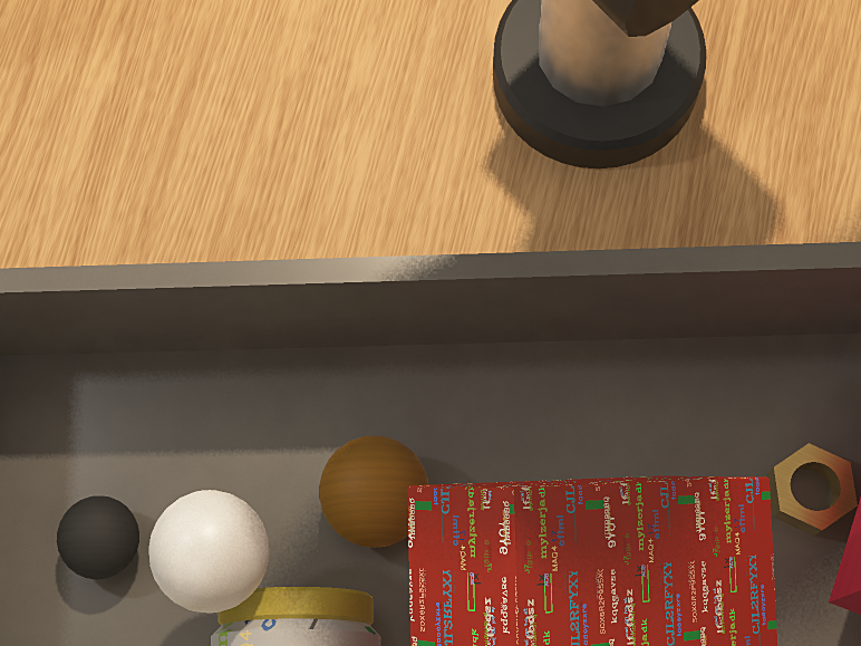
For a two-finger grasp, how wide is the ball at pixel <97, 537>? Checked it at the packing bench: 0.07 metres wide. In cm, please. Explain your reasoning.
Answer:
Actual size ~ 7.0 cm (as stated)
So the width is 7.0 cm.
